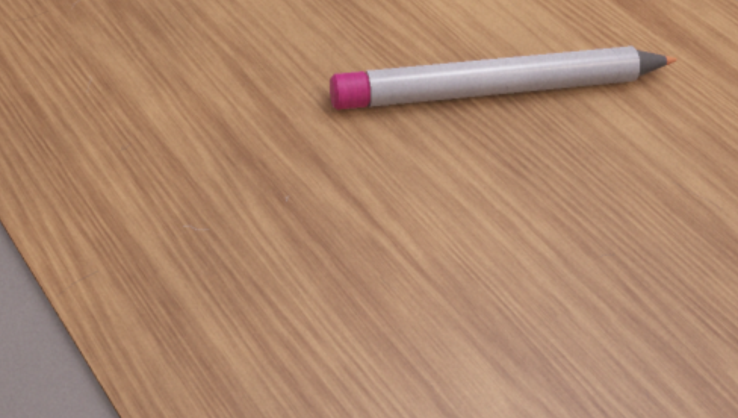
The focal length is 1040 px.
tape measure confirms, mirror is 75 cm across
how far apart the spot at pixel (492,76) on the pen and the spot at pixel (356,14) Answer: 5.5 cm.
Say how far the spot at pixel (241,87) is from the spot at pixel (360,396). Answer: 11 cm.
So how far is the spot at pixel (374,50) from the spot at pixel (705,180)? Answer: 10.6 cm.
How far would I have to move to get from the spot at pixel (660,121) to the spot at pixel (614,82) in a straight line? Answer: 1.8 cm.
